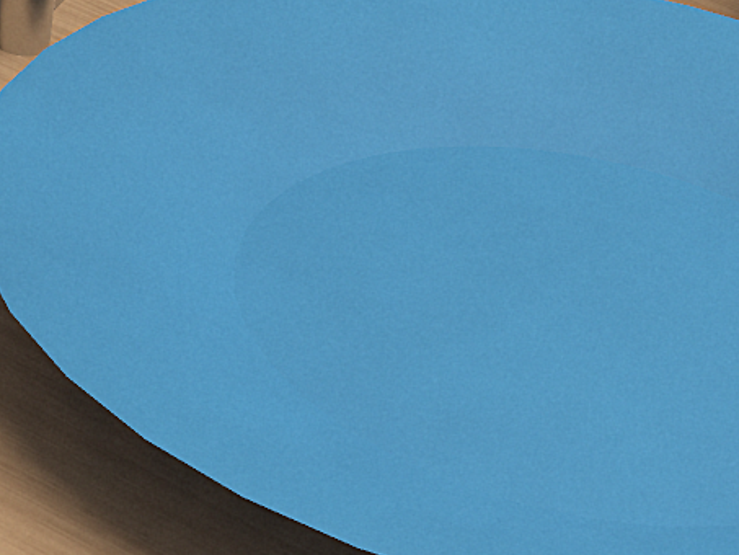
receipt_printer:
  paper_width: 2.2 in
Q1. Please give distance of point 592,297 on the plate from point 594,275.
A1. It's about 0.3 in.

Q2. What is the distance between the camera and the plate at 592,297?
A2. About 20.6 in.

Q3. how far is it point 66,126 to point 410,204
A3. The distance is about 2.5 in.

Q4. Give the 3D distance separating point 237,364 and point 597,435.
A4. Approximately 2.3 in.

